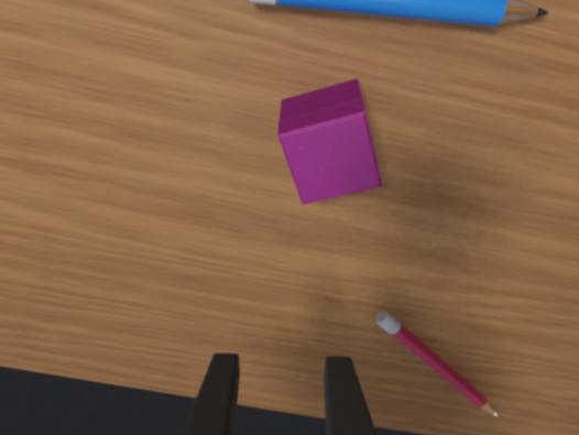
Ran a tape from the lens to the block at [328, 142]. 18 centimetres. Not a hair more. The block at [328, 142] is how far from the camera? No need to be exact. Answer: The stated value is 18 centimetres.
